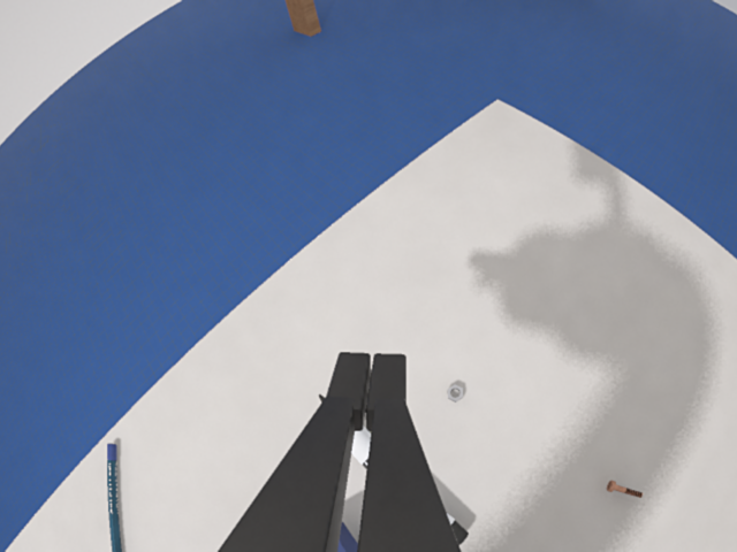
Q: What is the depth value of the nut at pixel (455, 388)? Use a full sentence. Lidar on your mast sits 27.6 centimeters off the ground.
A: The distance between the lens and the nut at pixel (455, 388) is 23.5 centimeters.
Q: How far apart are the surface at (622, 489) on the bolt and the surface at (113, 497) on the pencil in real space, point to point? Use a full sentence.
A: Going straight from the surface at (622, 489) on the bolt to the surface at (113, 497) on the pencil covers 36.8 centimeters.
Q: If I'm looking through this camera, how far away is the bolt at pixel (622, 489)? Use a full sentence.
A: The distance from the camera to the bolt at pixel (622, 489) is 17.9 centimeters.
